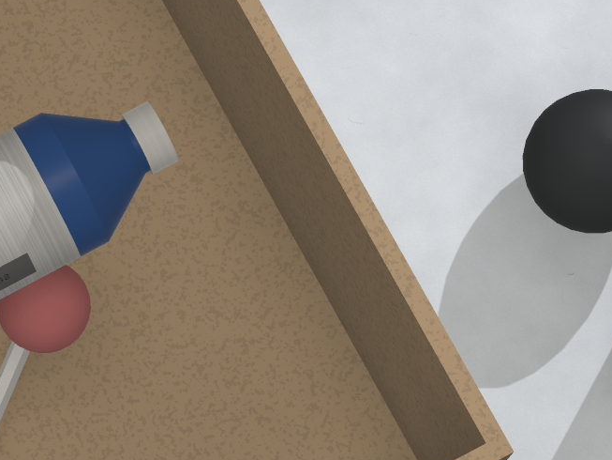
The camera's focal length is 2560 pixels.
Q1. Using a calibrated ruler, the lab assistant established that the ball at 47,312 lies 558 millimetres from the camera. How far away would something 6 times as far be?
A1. It works out to 3348 millimetres.

